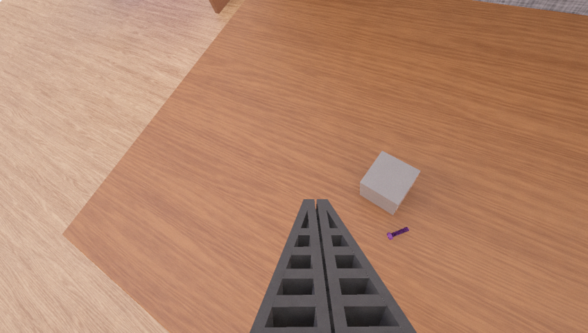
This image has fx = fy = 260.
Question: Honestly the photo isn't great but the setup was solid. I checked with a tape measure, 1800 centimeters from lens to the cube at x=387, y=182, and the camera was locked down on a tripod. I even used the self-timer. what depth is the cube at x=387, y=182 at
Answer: I think there's been a mix-up: it looks like 32.5 centimeters, not 1800 centimeters.

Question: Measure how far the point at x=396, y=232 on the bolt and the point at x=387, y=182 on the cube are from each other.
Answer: ~7 centimeters

